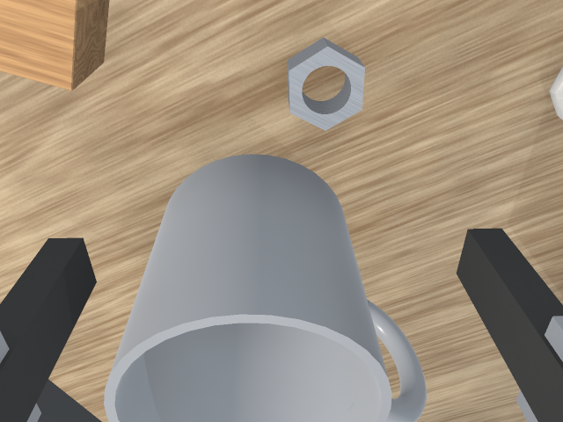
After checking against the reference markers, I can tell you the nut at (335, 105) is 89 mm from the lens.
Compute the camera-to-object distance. 89 mm
